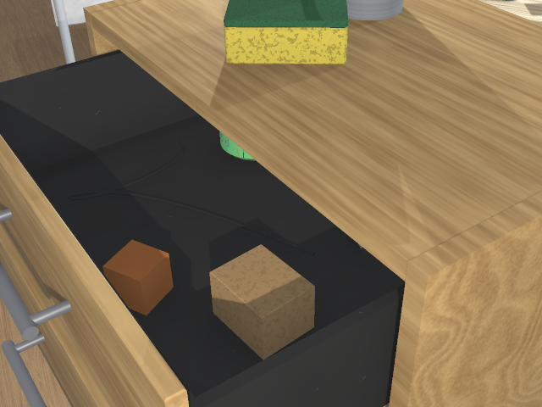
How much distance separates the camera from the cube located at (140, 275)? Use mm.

526

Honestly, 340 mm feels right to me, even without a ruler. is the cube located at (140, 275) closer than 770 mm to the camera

yes

